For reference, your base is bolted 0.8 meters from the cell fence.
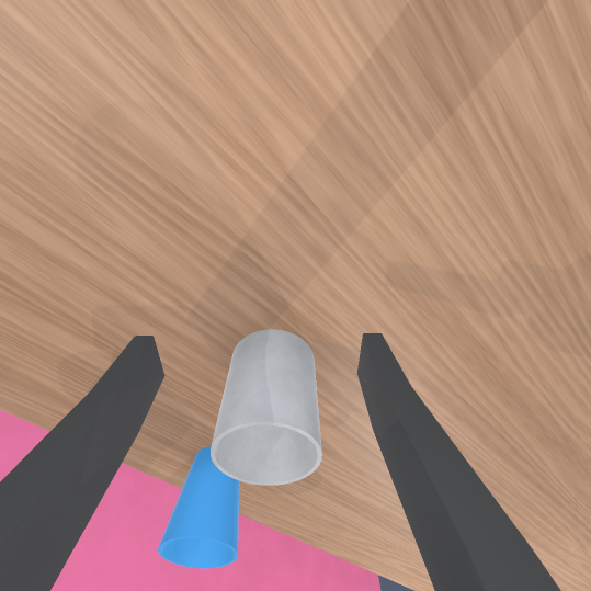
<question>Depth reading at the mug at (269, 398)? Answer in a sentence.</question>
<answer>The mug at (269, 398) is at a depth of 0.203 meters.</answer>
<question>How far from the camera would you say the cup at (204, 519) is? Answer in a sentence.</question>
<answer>The cup at (204, 519) sits 0.285 meters from the camera.</answer>
